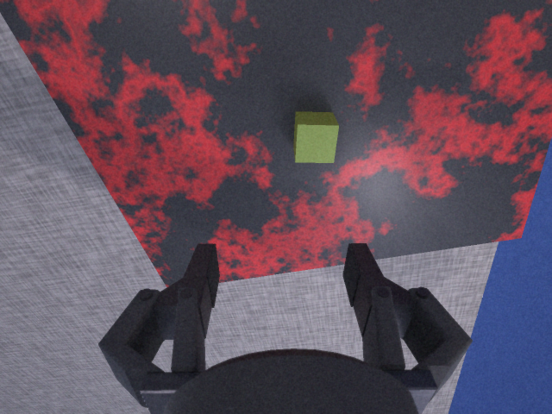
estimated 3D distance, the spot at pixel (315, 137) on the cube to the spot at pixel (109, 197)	8.1 in
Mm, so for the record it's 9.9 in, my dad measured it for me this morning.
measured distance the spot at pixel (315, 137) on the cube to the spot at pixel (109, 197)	9.9 in
